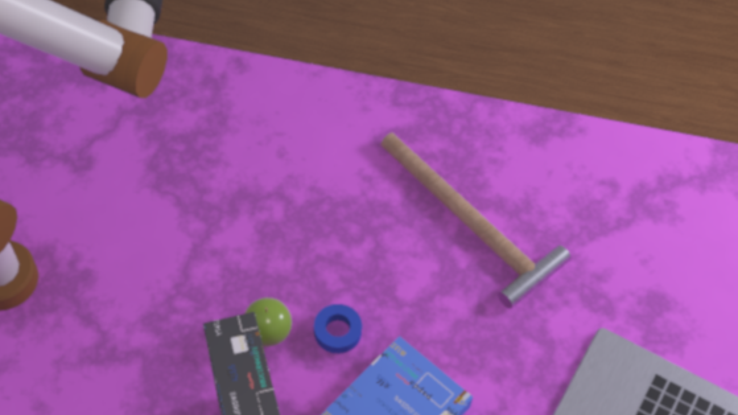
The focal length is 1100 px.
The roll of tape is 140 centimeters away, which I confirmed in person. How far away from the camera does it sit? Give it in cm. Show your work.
Distance from the camera = 140.0 cm (your figure)
So the depth is 140.0 cm.
